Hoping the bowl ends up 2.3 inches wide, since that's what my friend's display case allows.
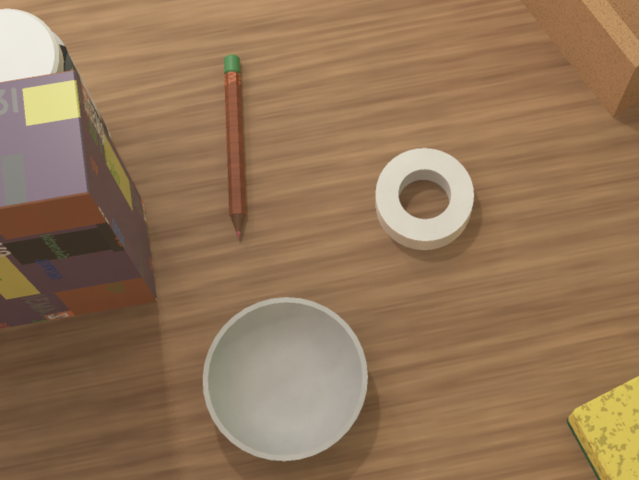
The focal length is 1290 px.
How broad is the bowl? About 3.7 inches.
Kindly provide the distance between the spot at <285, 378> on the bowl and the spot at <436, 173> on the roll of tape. About 6.1 inches.
